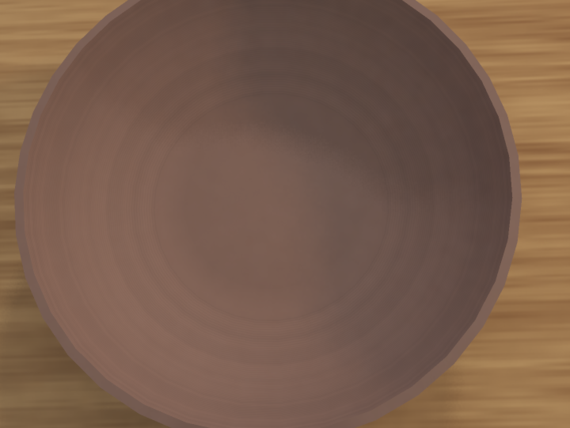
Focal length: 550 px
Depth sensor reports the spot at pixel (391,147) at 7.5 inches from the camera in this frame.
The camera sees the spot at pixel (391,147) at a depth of 7.5 inches.
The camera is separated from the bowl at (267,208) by 7.5 inches.
